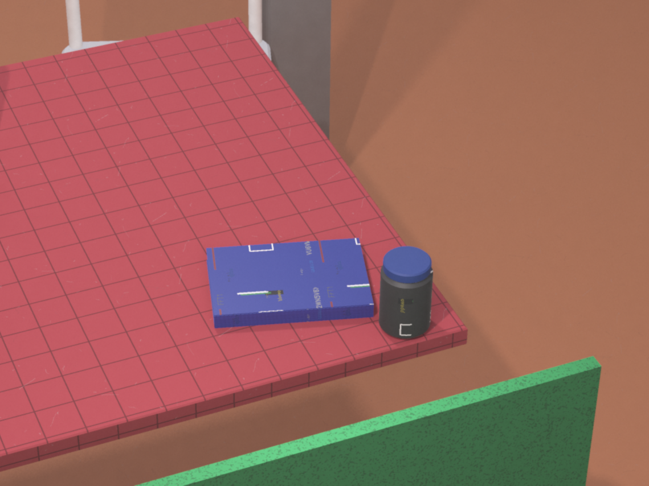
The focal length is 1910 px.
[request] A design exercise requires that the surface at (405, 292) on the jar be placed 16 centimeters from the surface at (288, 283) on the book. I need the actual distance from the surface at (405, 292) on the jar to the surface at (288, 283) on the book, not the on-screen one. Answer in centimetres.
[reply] 19 centimeters
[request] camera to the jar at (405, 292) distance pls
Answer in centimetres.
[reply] 250 centimeters
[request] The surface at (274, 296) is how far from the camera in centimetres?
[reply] 259 centimeters
